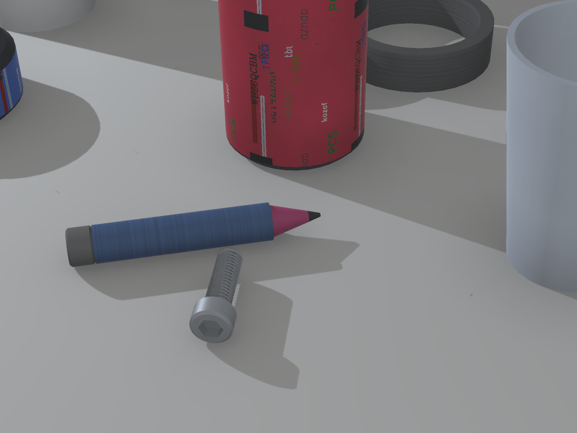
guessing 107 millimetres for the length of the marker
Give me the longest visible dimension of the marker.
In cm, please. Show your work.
Distance ~ 49.0 cm
Edges: (66, 248), (320, 214)
Apparent span = sqrt((320 - 66)**2 + (248 - 214)**2) = 256 px
Focal length ~ 1070 px
Physical span = distance * apparent span / focal length = 49.0 * 256 / 1070 = 11.7 cm
